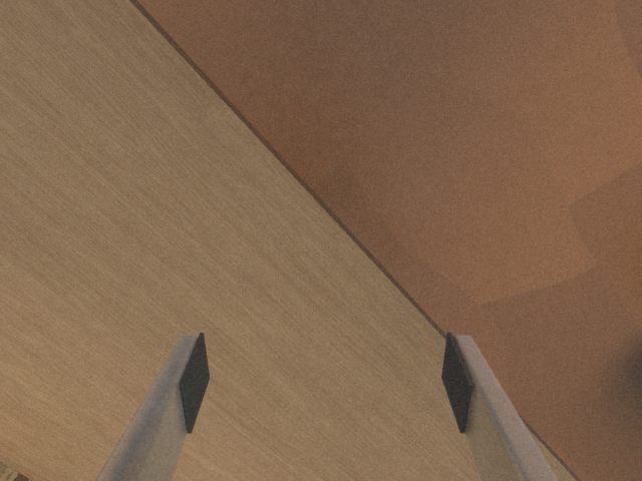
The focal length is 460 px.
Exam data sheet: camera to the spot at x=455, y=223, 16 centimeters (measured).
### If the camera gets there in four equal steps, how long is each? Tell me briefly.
That would be 4 centimeters.

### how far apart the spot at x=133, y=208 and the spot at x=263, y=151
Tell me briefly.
It comes to 34.3 centimeters.

